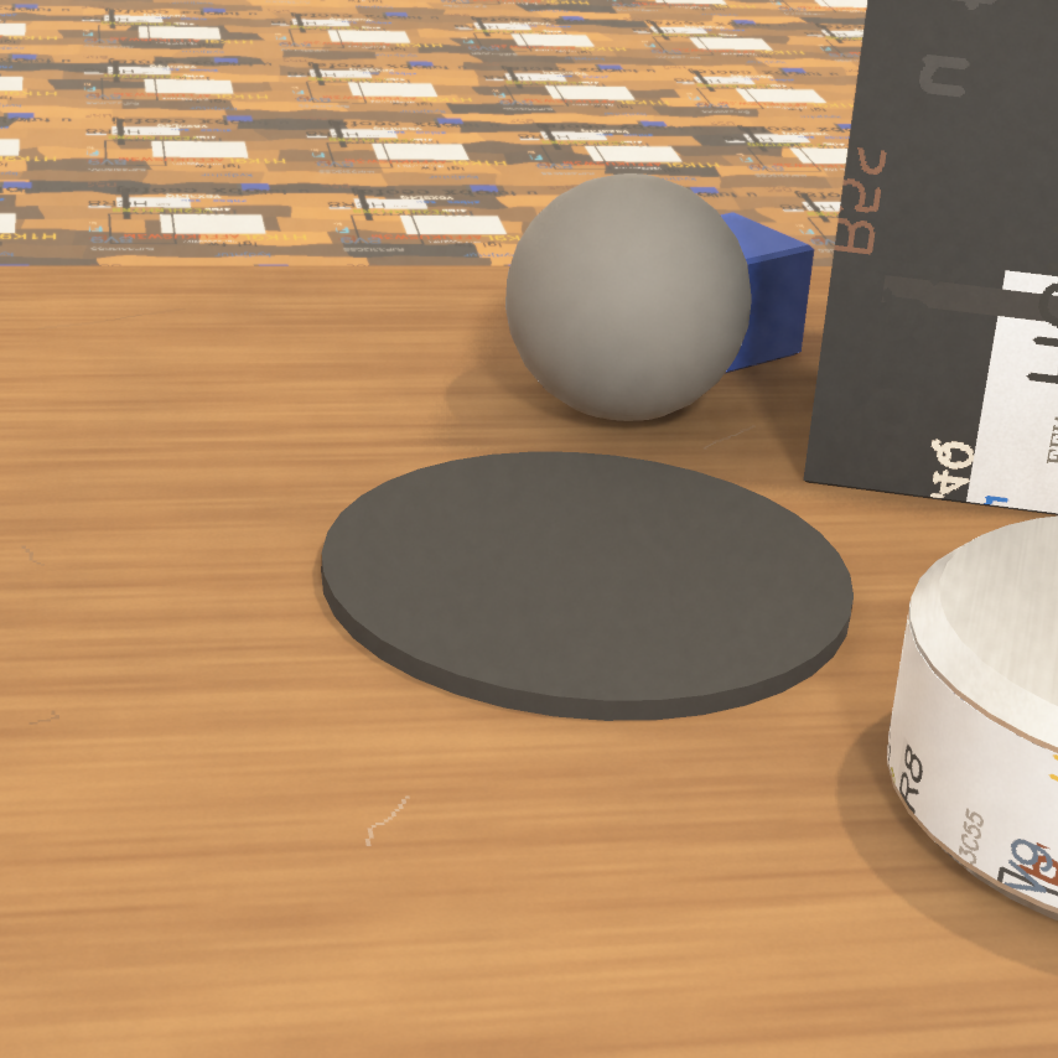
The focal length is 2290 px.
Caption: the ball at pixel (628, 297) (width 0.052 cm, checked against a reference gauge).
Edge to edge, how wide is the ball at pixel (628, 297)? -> That 0.052 cm doesn't fit this picture. I'd estimate 0.052 m.
